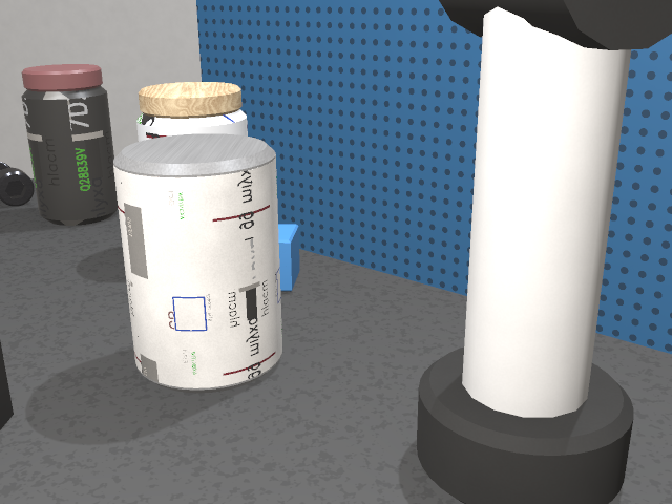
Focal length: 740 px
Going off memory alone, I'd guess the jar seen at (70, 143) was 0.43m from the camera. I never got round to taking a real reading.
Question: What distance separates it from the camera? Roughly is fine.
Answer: 0.56m.

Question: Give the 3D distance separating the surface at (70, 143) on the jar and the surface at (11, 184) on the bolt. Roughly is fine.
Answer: 0.12m.

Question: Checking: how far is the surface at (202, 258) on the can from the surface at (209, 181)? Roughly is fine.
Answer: 0.03m.

